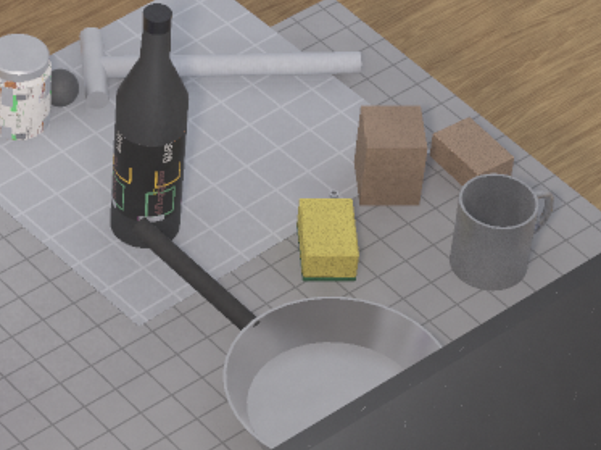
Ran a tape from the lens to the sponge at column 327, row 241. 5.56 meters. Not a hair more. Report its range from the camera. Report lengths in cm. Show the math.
Distance ≈ 556.0 cm (from the question)
There's nothing to calculate: the depth is 556.0 cm.
